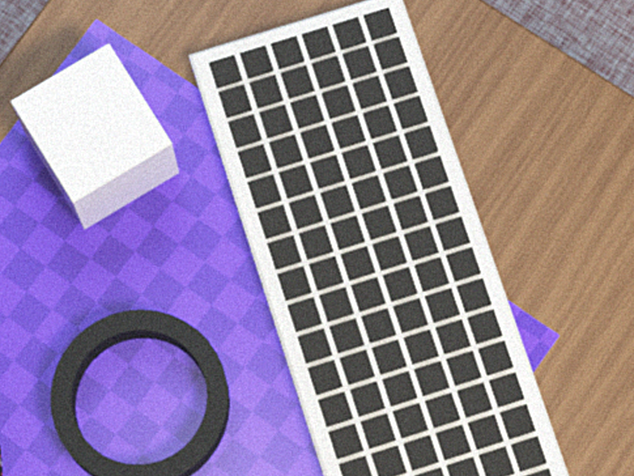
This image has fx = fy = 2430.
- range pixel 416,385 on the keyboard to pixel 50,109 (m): 0.26
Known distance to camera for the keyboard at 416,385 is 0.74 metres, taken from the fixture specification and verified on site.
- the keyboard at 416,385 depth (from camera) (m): 0.74
